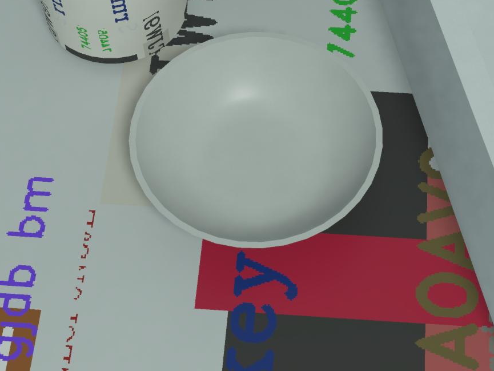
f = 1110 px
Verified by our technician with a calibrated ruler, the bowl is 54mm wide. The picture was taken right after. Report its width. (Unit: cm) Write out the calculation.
True size = 5.4 cm (as stated)
There's nothing to calculate: the width is 5.4 cm.
